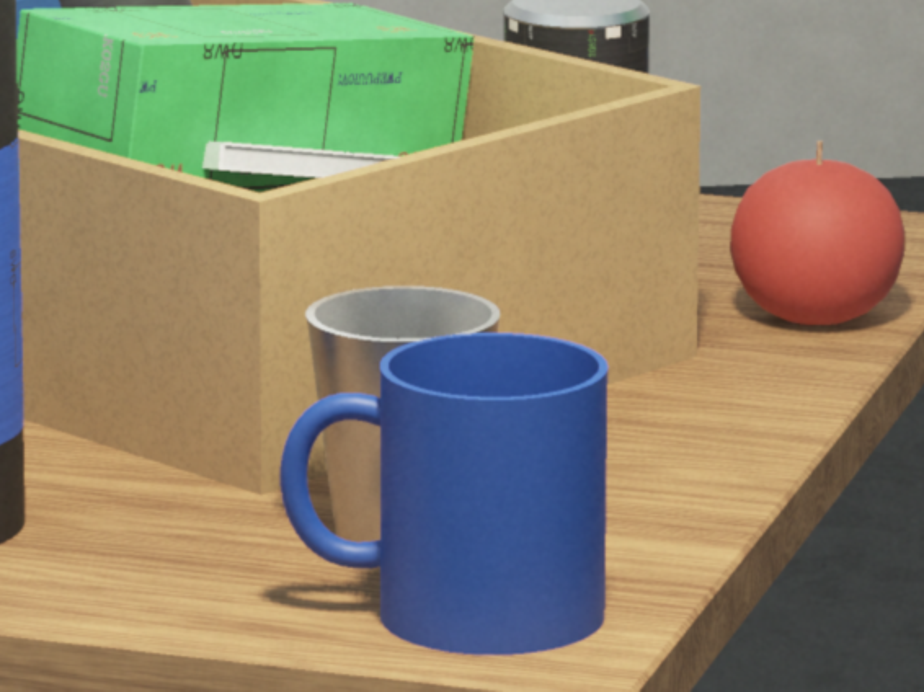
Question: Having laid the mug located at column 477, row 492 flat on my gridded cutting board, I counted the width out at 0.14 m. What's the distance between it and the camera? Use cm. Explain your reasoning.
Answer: True size = 14.0 cm (your figure)
Edges: (281, 494), (606, 494)
Size in the image = 606 - 281 = 325 px
Focal length ≈ 5170 px
Distance from the camera = focal length * true size / size in the image = 5170 * 14.0 / 325 = 222.7 cm
